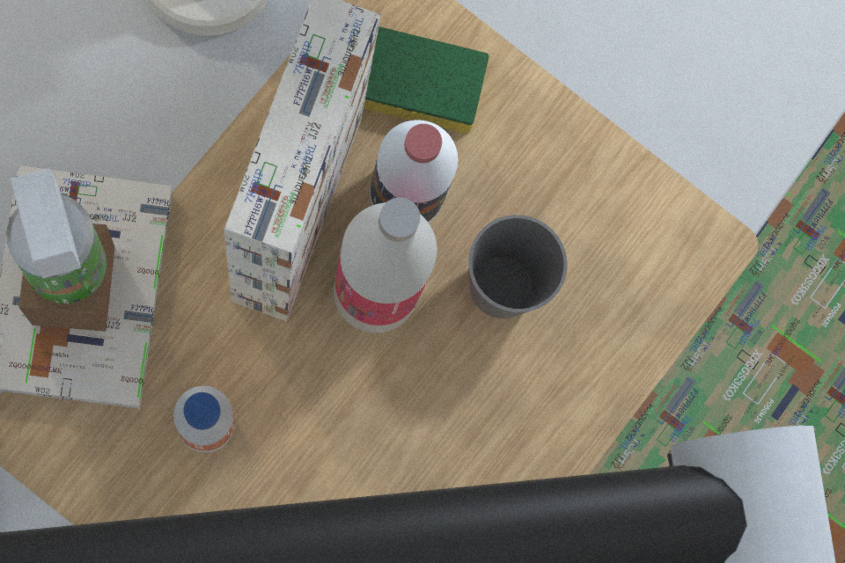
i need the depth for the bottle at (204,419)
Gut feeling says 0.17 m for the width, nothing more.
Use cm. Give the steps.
Physical size ≈ 4.7 cm
Endpoints: (176, 426), (232, 412)
Size in pixels = √((232 − 176)² + (426 − 412)²) = 58 px
Focal length ≈ 1840 px
Distance = focal length × physical size / size in pixels = 1840 × 4.7 / 58 = 149.1 cm
